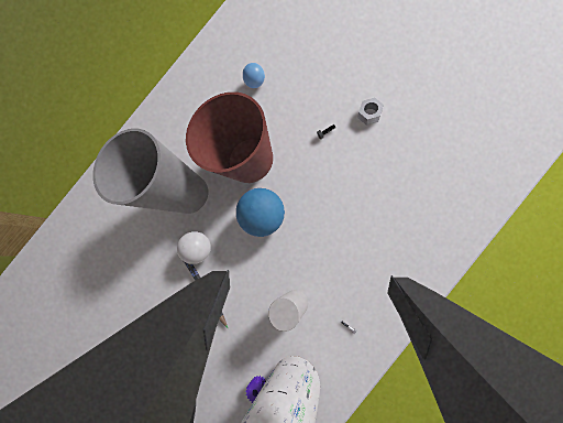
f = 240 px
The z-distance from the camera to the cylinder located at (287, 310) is 22.3 centimetres.
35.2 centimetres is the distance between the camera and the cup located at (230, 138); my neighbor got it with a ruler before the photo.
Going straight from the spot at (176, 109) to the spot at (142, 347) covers 42.9 centimetres.
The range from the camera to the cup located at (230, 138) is 35.2 centimetres.
